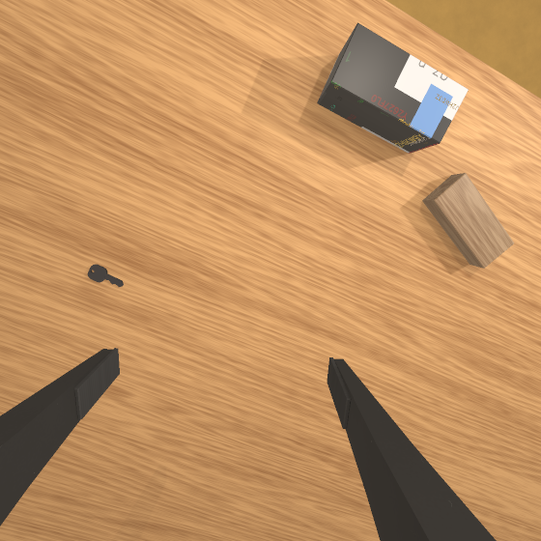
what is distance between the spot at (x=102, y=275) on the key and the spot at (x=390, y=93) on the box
0.358m.
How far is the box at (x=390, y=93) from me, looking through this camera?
0.276m.
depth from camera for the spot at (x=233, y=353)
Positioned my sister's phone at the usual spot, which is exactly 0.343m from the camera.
0.384m.
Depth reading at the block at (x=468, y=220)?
0.341m.
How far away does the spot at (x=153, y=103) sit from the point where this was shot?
0.317m.
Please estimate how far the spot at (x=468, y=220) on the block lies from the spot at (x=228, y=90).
0.303m.
